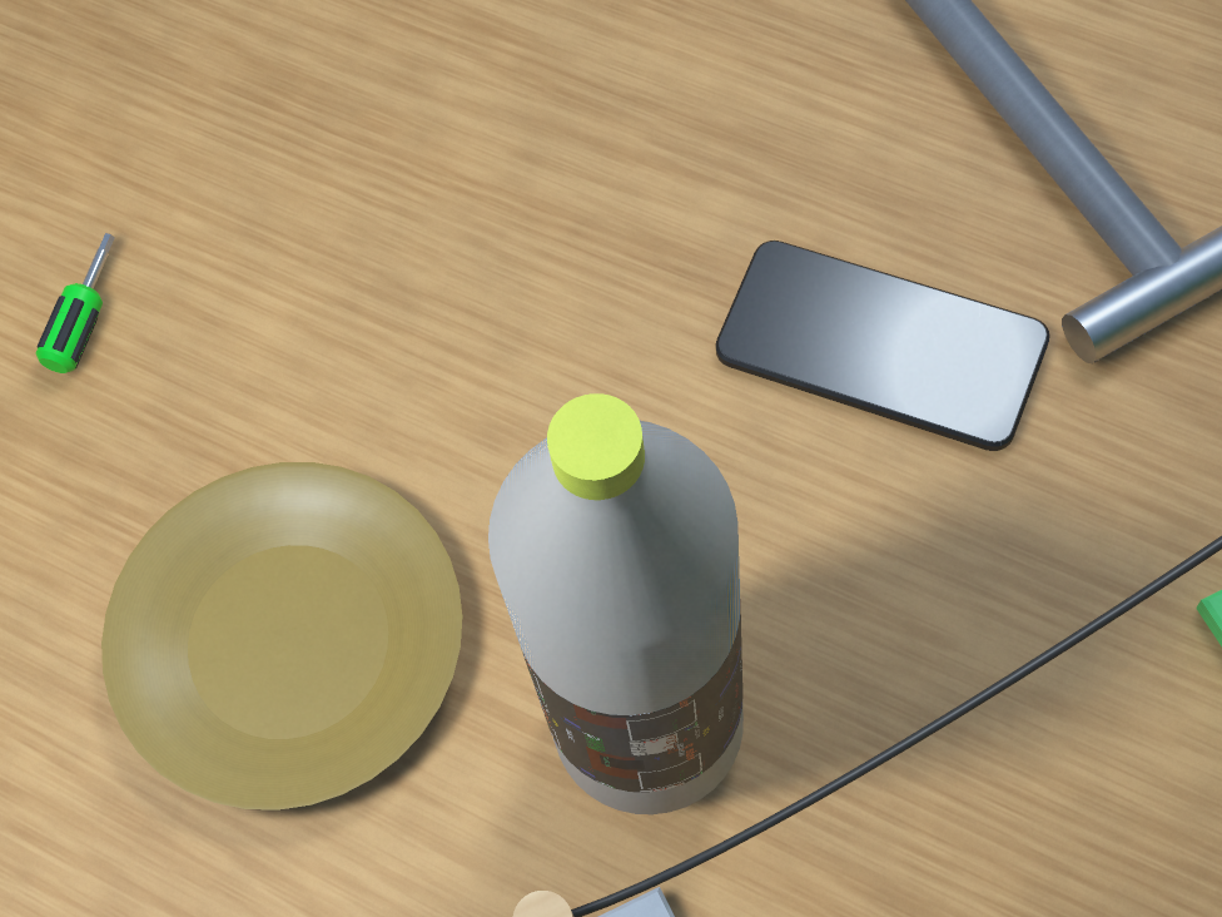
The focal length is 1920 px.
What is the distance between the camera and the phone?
93.7 cm
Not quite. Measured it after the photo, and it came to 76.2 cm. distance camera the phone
76.2 cm
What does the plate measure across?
14.1 cm
